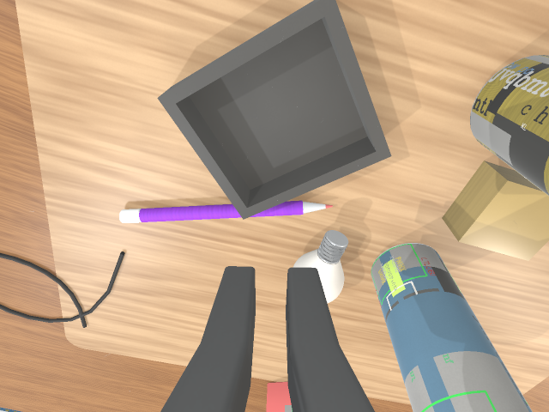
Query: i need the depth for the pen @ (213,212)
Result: 22 cm.
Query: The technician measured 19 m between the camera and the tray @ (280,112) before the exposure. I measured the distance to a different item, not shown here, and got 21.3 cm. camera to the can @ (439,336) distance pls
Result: Looks like 17.4 cm.
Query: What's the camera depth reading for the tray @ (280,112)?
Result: It looks closer to 18.7 cm, so I'd double-check that 19 m.
